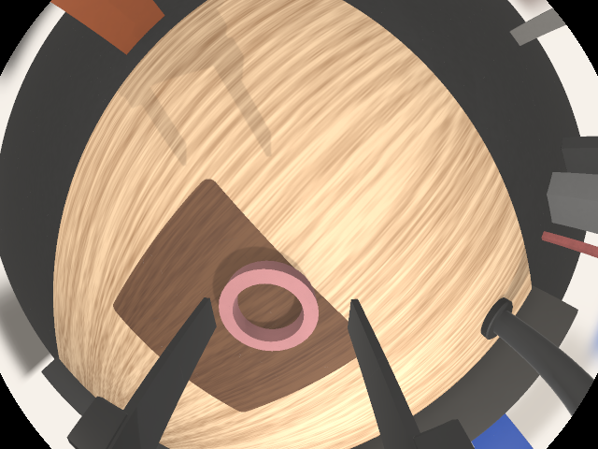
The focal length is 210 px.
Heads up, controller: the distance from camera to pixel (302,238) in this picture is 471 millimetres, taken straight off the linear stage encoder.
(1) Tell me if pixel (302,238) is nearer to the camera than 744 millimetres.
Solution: Yes.
